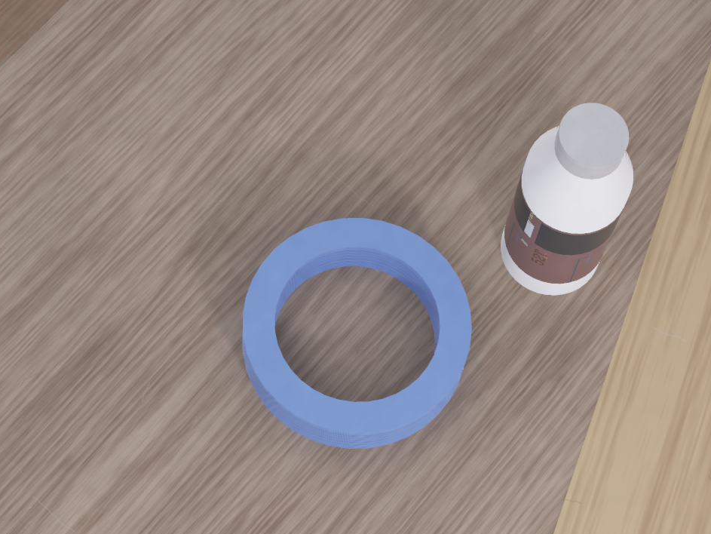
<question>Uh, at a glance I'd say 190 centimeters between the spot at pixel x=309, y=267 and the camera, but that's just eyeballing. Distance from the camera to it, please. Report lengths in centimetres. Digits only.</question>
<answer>95.7</answer>
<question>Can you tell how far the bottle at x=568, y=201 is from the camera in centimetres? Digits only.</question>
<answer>88.6</answer>
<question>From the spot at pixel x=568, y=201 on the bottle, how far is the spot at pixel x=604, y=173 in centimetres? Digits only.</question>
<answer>2.3</answer>
